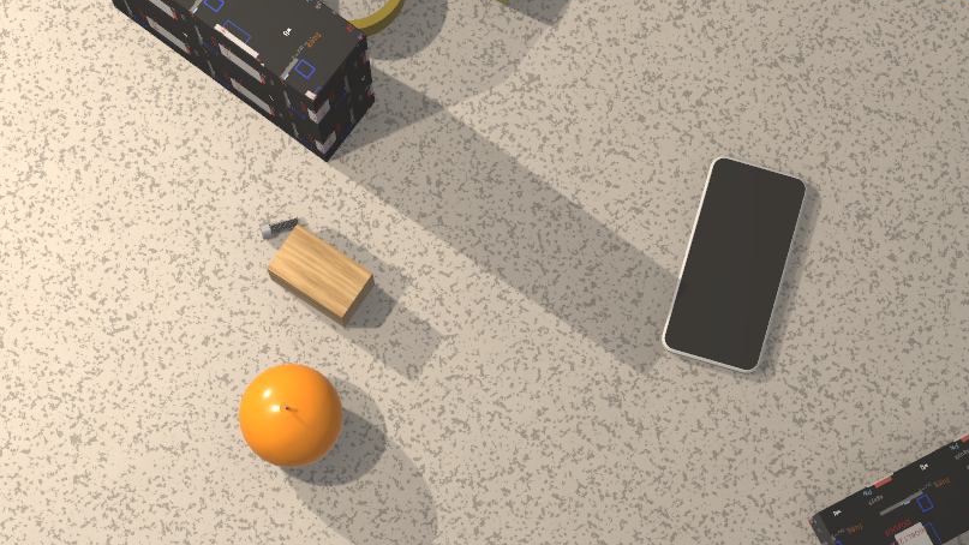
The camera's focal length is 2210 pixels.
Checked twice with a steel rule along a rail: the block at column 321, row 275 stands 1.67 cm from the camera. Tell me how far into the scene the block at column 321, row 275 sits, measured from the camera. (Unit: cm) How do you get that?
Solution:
1.67 cm can't be right, so I'll go by the picture.
Real size ≈ 4.6 cm
Edge pixels: (304, 300), (337, 250)
Apparent size = sqrt((337 - 304)^2 + (300 - 250)^2) = 60 px
Distance from the camera = focal length * real size / apparent size = 2210 * 4.6 / 60 = 169.4 cm
